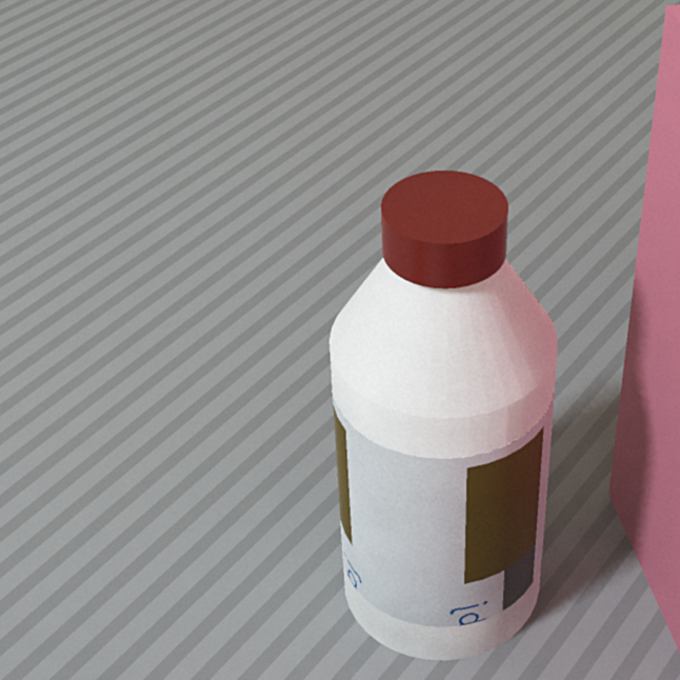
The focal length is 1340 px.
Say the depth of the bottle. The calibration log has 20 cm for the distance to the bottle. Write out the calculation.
Depth: about 20.0 cm (from the question)
There's nothing to calculate: the depth is 20.0 cm.
